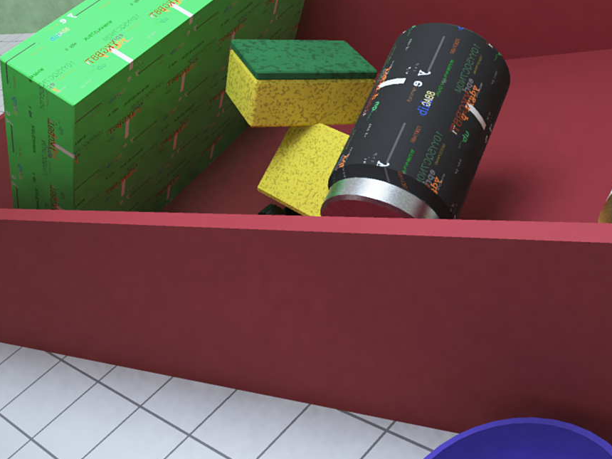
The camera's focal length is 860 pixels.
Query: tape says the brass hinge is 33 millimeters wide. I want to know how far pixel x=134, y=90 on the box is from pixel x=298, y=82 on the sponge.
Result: 110 millimeters
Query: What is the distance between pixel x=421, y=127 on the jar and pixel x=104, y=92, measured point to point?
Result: 206 millimeters
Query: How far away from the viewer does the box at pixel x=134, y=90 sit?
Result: 568 millimeters
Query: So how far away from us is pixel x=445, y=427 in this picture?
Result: 410 millimeters
